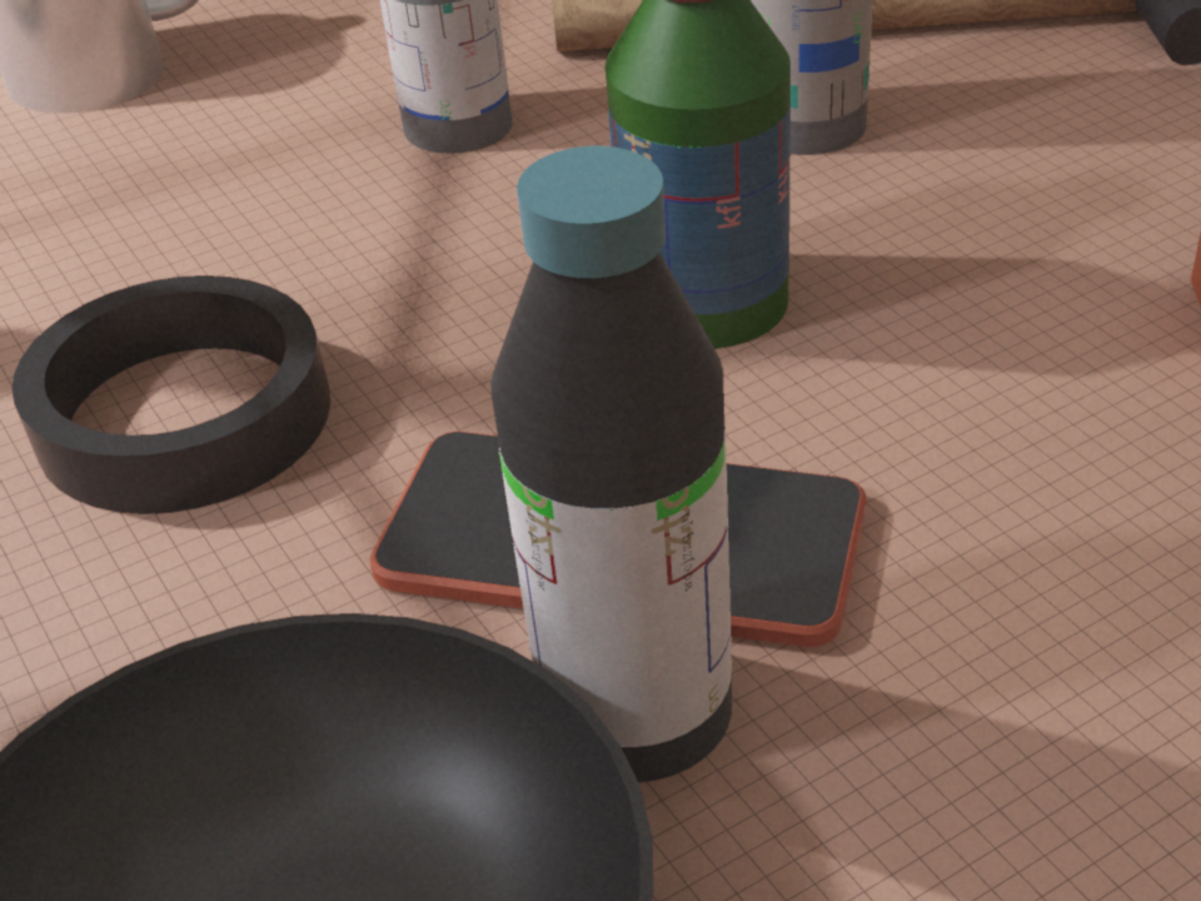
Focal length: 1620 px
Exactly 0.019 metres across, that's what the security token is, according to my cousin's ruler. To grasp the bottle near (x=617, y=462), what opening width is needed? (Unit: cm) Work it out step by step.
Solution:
Distance from the camera ≈ 36.8 cm
Edges: (505, 480), (725, 447)
Span in the image = √((725 - 505)² + (480 - 447)²) = 222 px
Physical span = distance from the camera · span in the image / focal length = 36.8 · 222 / 1620 = 5.0 cm
